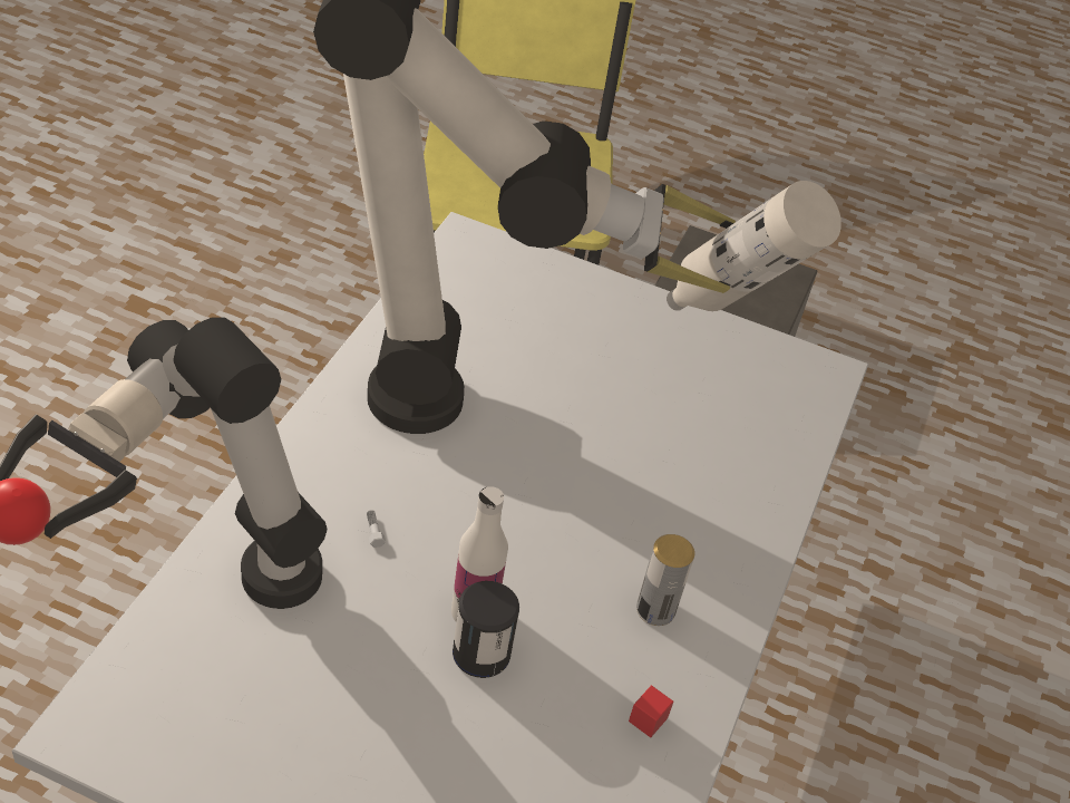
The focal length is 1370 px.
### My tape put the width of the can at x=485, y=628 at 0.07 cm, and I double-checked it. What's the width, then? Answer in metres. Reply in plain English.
About 0.07 meters, going by the photo. Is 0.07 cm a typo?

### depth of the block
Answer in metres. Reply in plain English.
Around 1.66 meters.

